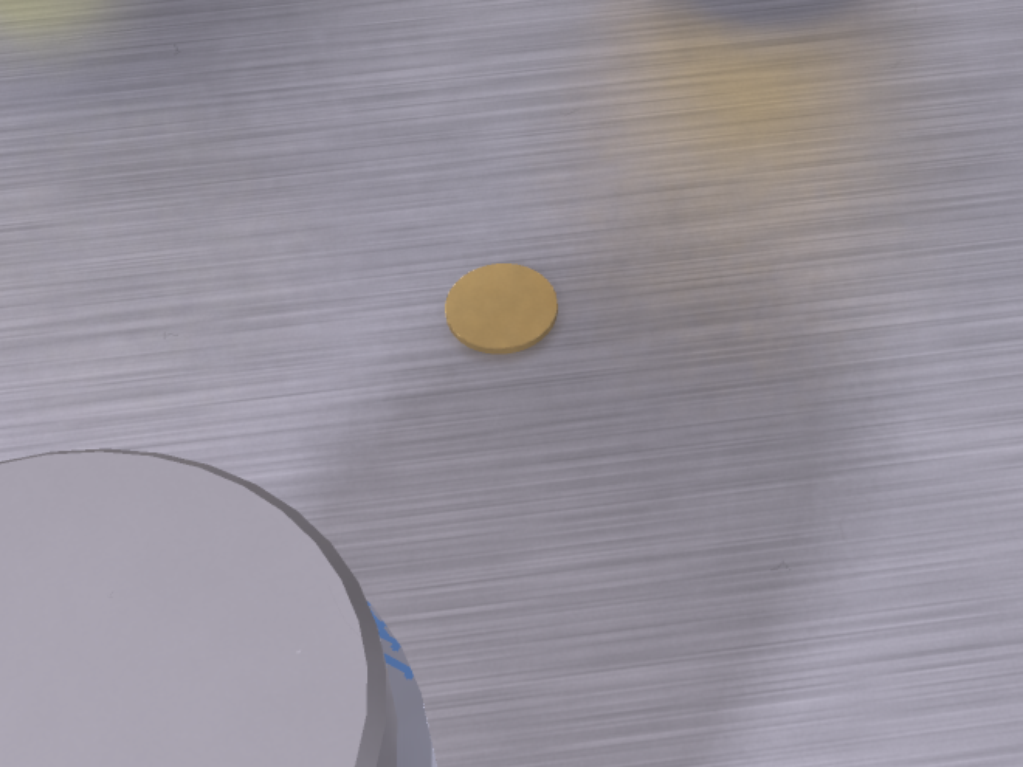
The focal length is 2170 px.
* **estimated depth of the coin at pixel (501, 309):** 444 mm.
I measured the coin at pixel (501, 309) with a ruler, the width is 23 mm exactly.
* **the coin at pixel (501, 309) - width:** 23 mm.
